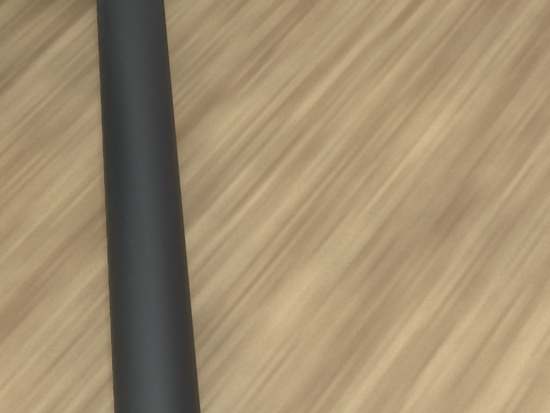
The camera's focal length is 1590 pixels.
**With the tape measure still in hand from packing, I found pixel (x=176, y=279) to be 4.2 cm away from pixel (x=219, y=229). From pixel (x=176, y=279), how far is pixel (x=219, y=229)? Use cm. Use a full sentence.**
From pixel (x=176, y=279) to pixel (x=219, y=229) it is 4.2 cm.

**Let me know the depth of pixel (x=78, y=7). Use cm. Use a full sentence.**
The camera sees pixel (x=78, y=7) at a depth of 54.5 cm.

